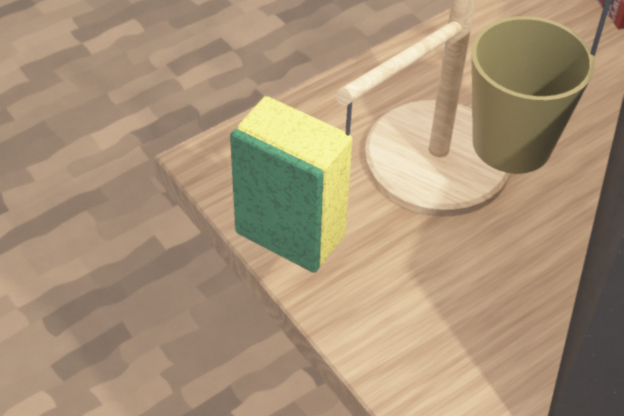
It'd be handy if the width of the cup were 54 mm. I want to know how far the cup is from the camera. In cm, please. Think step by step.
Physical size: about 7.1 cm
Opposite edges: (472, 67), (570, 118)
Apparent size = sqrt((570 - 472)^2 + (118 - 67)^2) = 110 px
Focal length: about 1090 px
Depth = focal length * physical size / apparent size = 1090 * 7.1 / 110 = 70.4 cm
